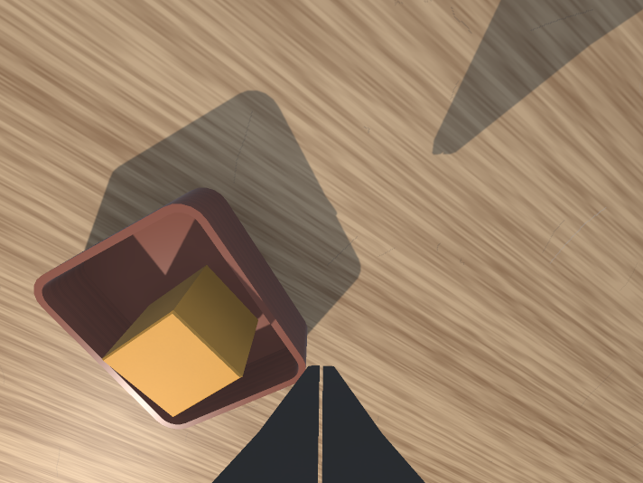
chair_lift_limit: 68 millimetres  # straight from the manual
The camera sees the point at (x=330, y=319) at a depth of 156 millimetres.
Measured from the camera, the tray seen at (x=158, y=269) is 141 millimetres away.
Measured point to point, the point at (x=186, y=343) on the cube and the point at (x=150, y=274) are 47 millimetres apart.
